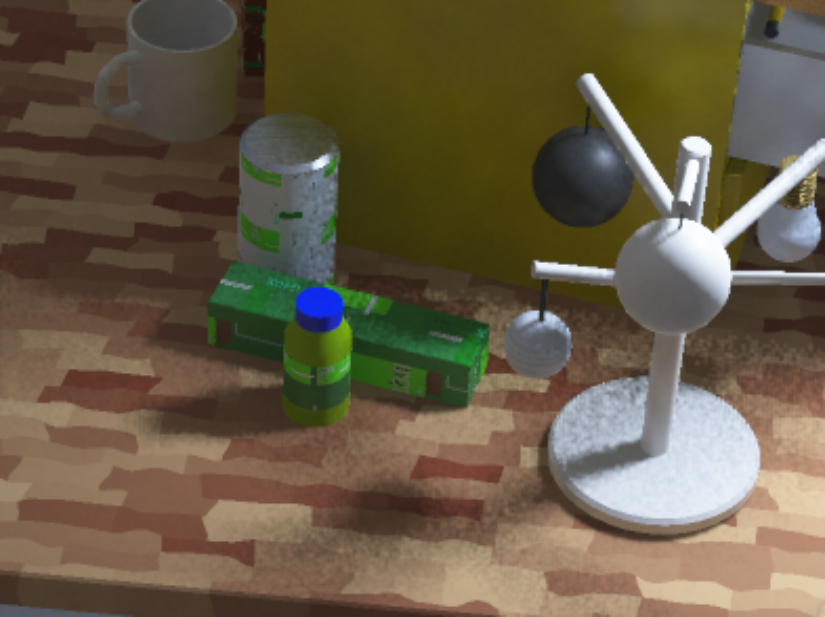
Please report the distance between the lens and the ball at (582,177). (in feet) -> 5.7
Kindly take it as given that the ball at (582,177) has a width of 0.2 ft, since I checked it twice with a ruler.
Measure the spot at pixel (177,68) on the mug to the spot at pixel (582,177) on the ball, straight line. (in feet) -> 1.3
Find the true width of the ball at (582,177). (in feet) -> 0.2
